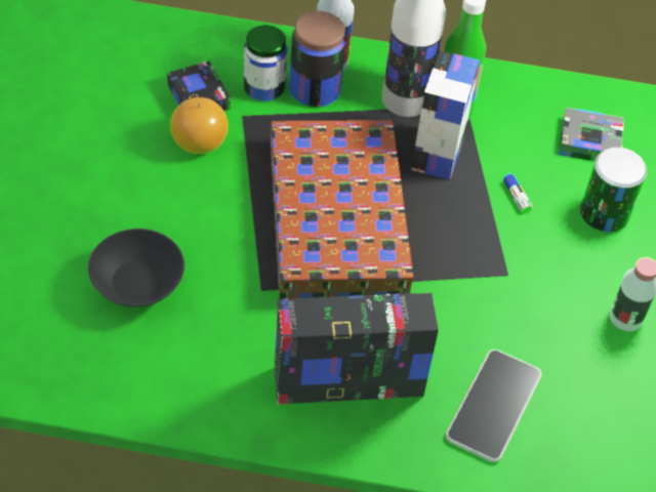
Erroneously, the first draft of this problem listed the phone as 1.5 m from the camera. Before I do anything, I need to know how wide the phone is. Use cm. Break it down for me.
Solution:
Distance ≈ 178.7 cm
Opposite edges: (467, 392), (520, 418)
Span in the image = sqrt((520 - 467)^2 + (418 - 392)^2) = 59 px
Focal length ≈ 1360 px
True span = distance * span in the image / focal length = 178.7 * 59 / 1360 = 7.8 cm
